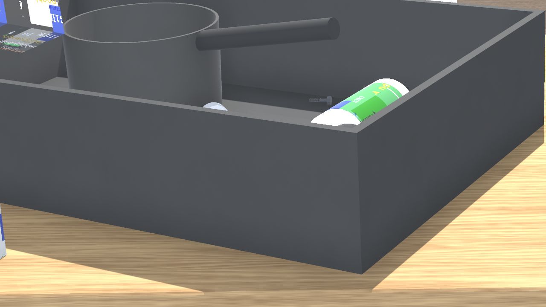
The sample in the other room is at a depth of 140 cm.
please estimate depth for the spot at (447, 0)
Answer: 471.8 cm
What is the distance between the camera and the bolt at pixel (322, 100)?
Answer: 154.1 cm
